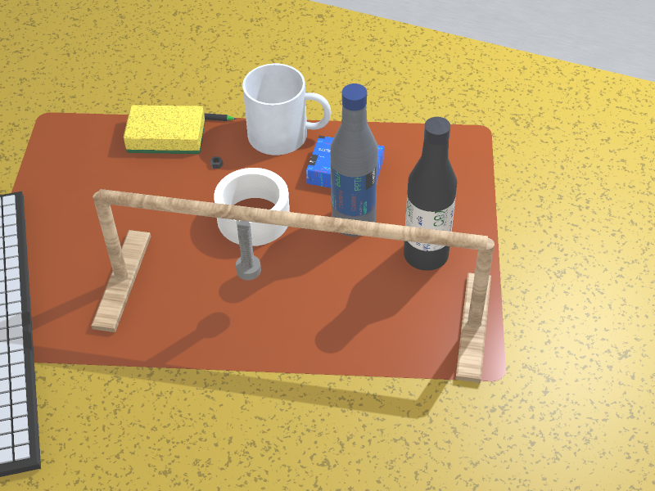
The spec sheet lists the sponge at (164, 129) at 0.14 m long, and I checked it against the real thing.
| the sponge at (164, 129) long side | 0.14 m |
